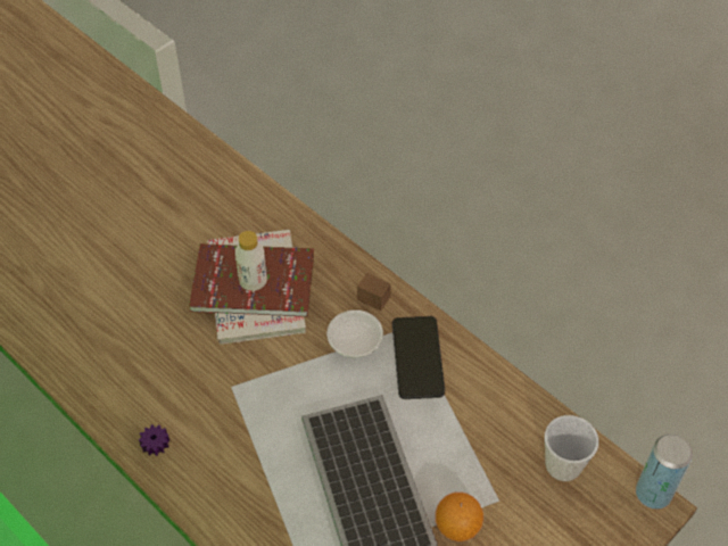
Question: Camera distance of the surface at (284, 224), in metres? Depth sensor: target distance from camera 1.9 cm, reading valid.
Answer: That 1.9 cm doesn't fit this picture. I'd estimate 1.95 m.

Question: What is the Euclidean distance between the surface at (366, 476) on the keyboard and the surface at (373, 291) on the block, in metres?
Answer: 0.32 m

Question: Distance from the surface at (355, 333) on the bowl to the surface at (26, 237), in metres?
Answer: 0.6 m

